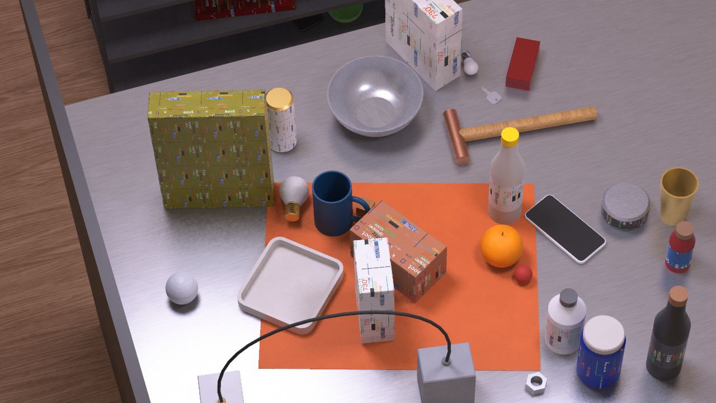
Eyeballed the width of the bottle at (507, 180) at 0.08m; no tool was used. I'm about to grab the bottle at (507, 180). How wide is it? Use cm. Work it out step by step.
Depth ≈ 342.6 cm
Endpoints: (490, 174), (524, 177)
Apparent size = √((524 − 490)² + (177 − 174)²) = 34 px
Focal length ≈ 1980 px
Physical size = depth × apparent size ÷ focal length = 342.6 × 34 ÷ 1980 = 5.9 cm
